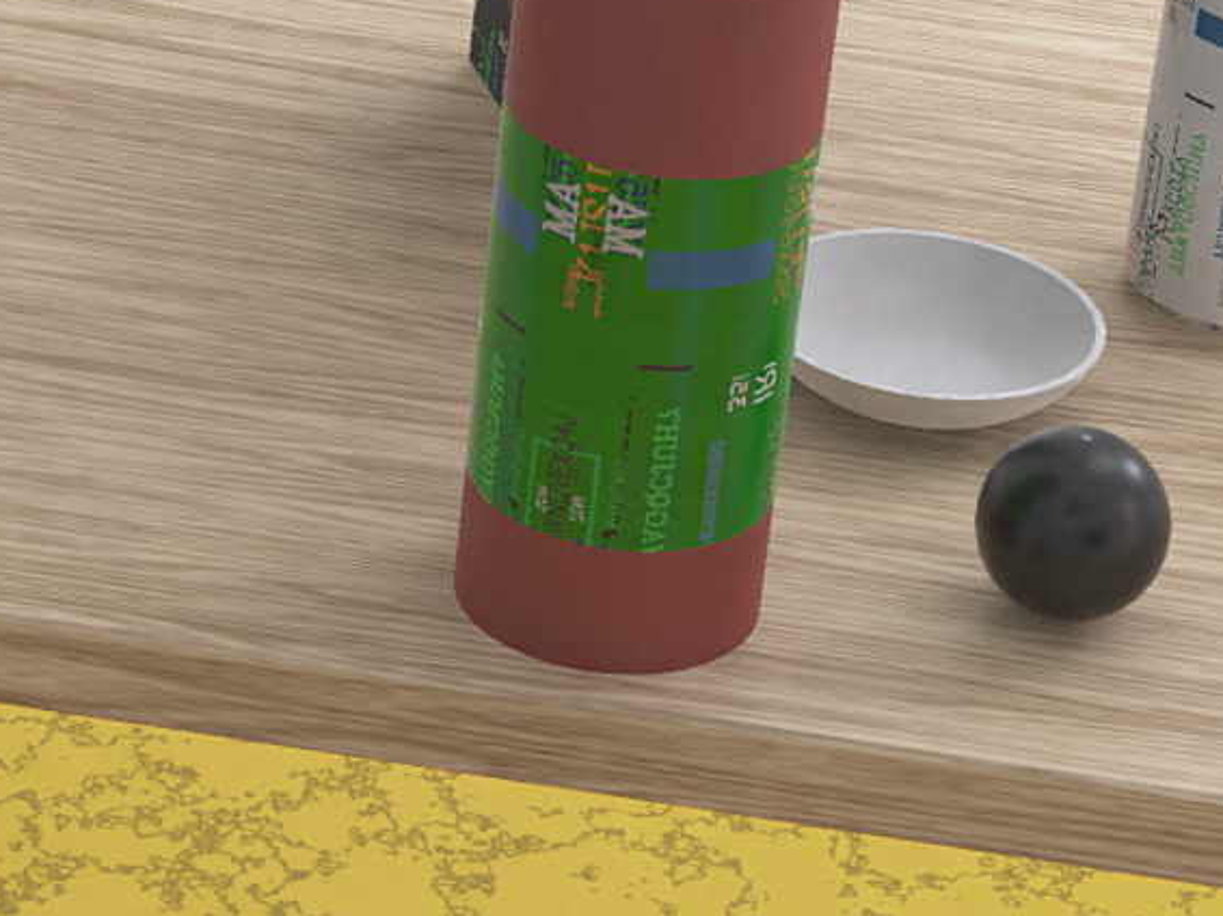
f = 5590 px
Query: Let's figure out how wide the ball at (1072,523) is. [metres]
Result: 0.06 metres.
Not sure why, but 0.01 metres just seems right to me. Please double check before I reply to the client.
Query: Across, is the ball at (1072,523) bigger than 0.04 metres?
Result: Yes.
